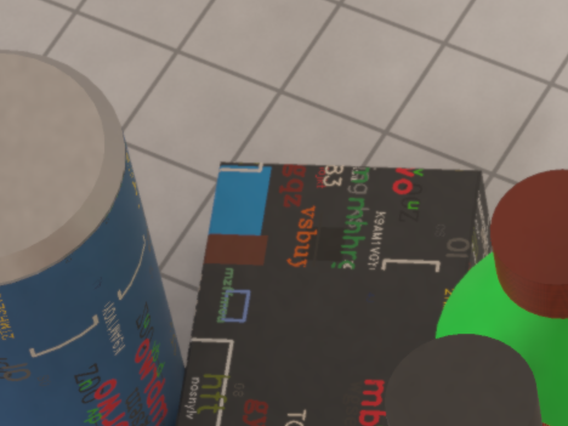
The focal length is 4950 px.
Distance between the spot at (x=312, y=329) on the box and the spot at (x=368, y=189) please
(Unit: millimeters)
I get 42 millimeters.
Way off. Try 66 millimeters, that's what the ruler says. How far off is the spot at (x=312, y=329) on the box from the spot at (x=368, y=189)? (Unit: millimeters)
Based on your figure, 66 millimeters.
